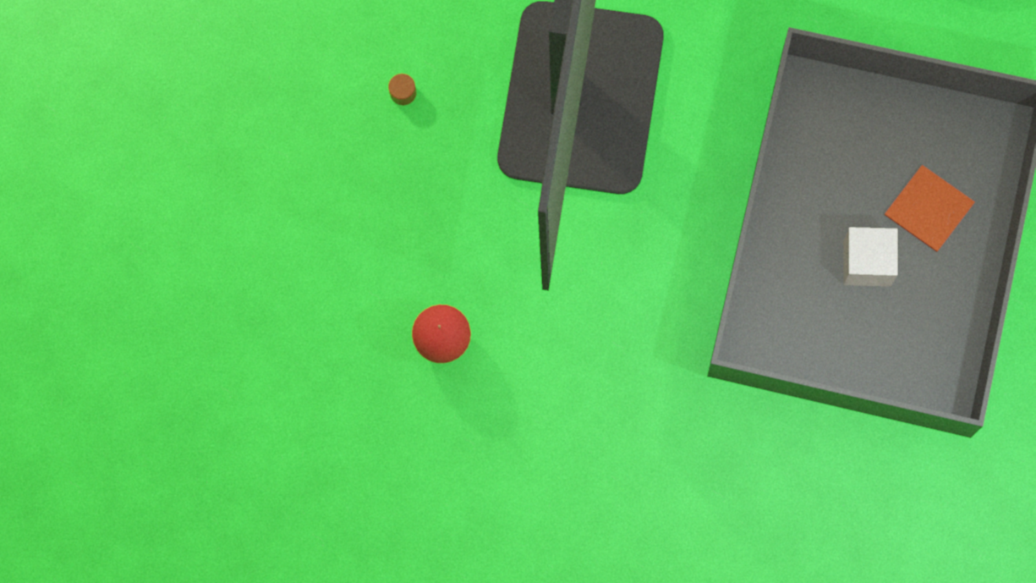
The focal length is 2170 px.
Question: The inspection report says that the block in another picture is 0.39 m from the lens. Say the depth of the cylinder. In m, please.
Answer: roughly 2.52 m

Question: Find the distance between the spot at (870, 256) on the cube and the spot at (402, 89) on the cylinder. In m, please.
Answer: roughly 0.57 m

